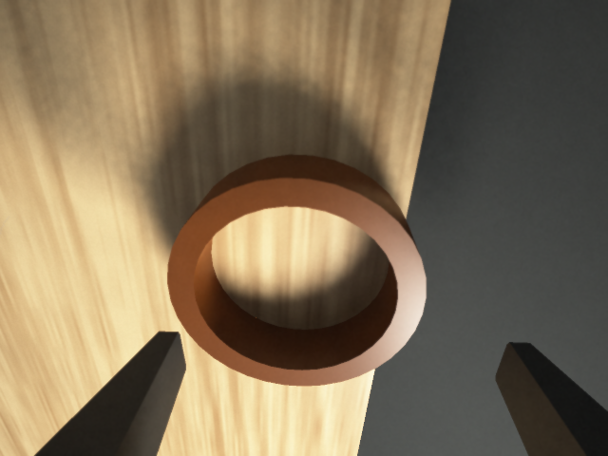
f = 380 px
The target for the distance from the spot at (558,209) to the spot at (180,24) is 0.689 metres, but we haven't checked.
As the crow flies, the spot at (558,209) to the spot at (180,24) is 0.151 metres.
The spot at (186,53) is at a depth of 0.125 metres.
